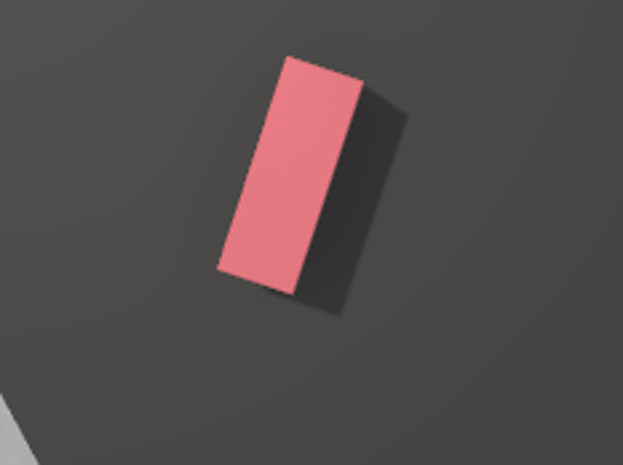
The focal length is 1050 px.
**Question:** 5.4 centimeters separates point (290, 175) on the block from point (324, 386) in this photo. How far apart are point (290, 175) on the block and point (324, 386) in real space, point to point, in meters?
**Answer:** 0.054 m

